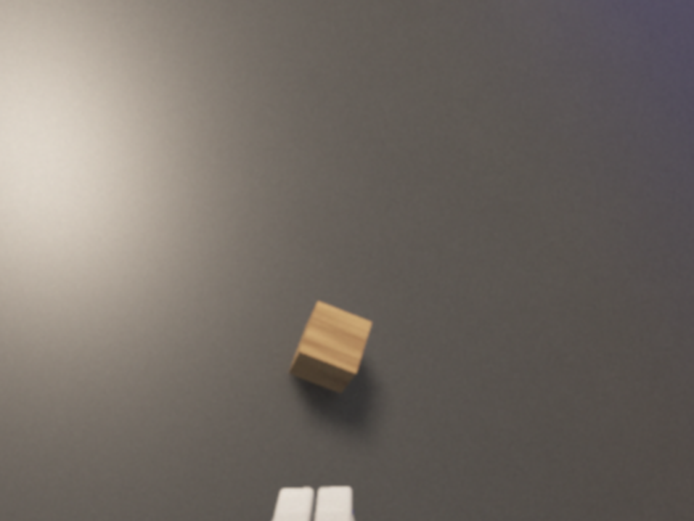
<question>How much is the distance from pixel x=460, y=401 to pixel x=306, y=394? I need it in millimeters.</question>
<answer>66 mm</answer>
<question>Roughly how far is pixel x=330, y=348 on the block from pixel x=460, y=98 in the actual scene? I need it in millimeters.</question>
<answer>193 mm</answer>
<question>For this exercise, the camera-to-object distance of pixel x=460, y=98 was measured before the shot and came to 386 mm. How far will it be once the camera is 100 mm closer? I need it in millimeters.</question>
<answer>286 mm</answer>
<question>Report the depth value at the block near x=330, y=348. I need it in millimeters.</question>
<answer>248 mm</answer>
